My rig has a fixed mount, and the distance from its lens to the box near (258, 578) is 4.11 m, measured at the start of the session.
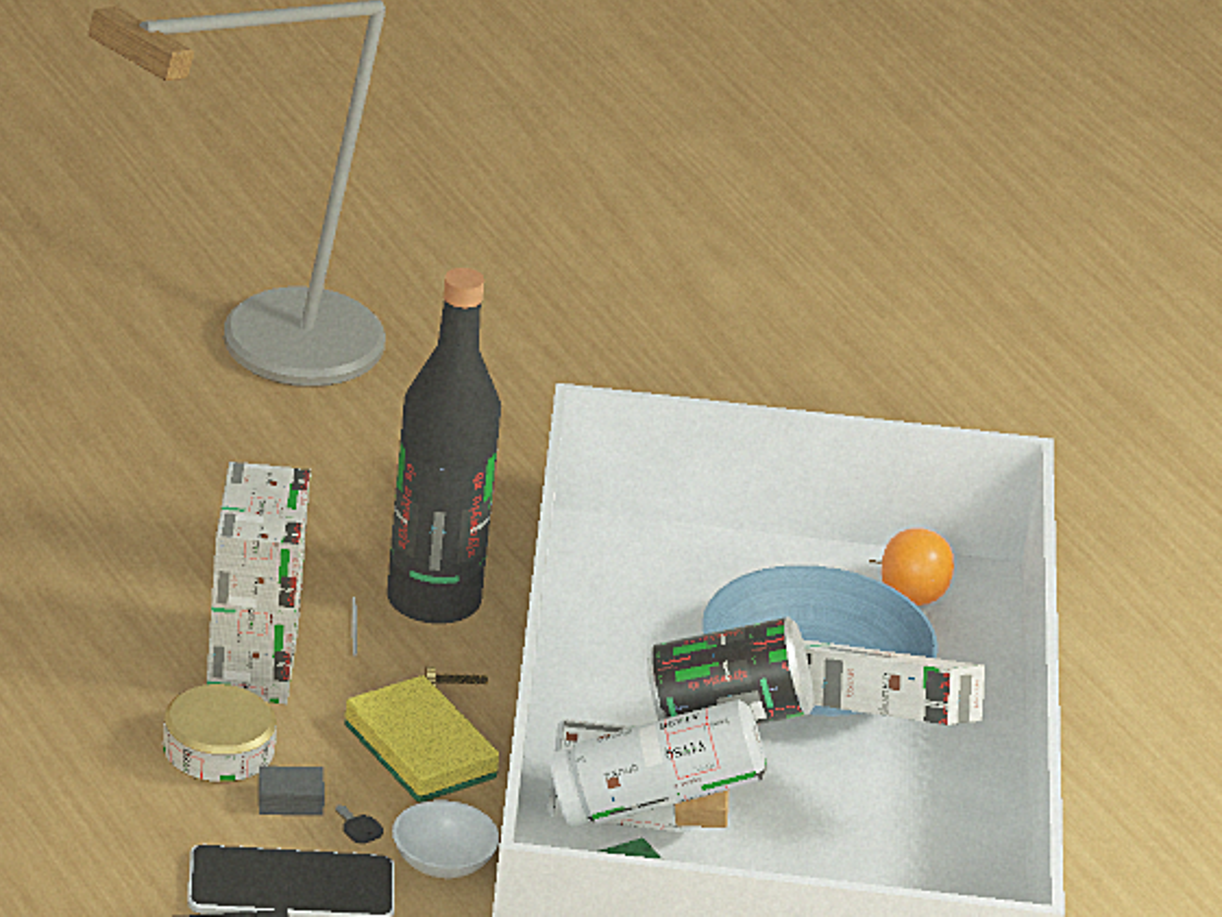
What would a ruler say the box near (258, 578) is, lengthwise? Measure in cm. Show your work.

Distance ≈ 411.0 cm (your figure)
Endpoints: (249, 689), (266, 466)
Apparent span = √((266 − 249)² + (689 − 466)²) = 224 px
Focal length ≈ 5130 px
Actual span = distance × apparent span ÷ focal length = 411.0 × 224 ÷ 5130 = 17.9 cm
